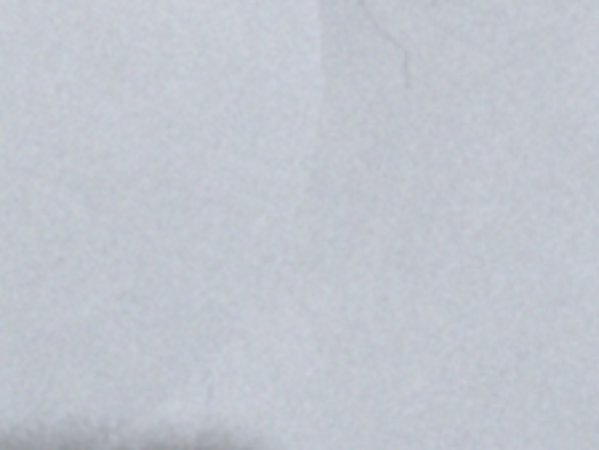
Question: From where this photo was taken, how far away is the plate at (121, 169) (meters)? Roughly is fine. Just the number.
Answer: 0.12

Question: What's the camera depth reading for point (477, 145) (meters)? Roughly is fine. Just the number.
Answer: 0.12

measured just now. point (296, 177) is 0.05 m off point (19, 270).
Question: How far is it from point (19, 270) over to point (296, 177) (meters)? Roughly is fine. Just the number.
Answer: 0.05

